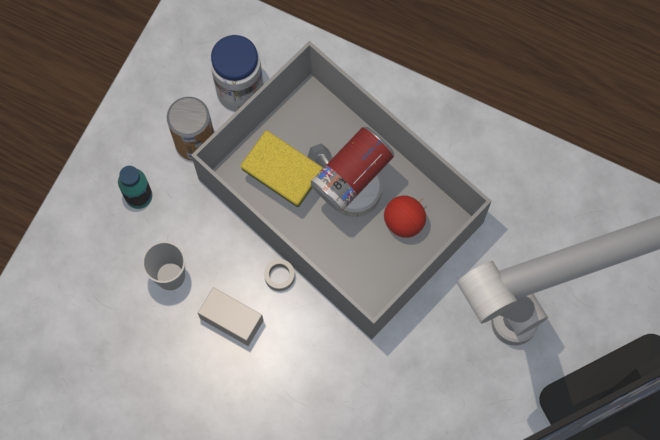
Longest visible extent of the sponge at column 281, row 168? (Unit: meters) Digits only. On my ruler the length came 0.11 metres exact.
0.11
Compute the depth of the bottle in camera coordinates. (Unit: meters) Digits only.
2.06
